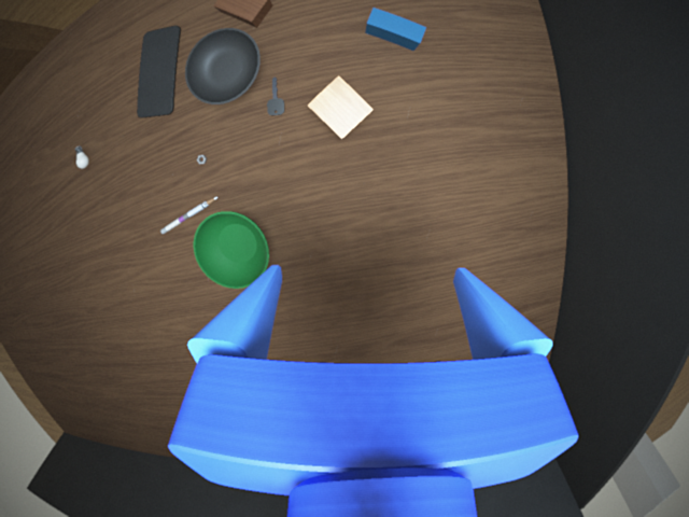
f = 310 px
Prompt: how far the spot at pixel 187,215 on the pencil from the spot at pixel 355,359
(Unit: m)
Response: Approx. 0.383 metres

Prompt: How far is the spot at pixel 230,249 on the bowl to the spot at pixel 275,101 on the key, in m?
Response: Approx. 0.234 metres

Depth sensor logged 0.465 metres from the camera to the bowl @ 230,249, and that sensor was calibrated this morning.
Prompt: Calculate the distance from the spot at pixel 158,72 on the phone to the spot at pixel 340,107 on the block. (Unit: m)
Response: Approx. 0.296 metres

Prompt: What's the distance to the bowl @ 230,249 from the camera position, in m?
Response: 0.465 metres

